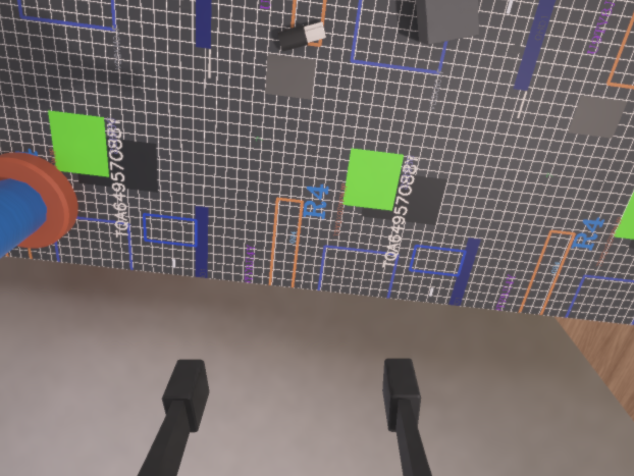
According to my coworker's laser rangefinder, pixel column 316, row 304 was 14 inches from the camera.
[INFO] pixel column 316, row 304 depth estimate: 14 inches
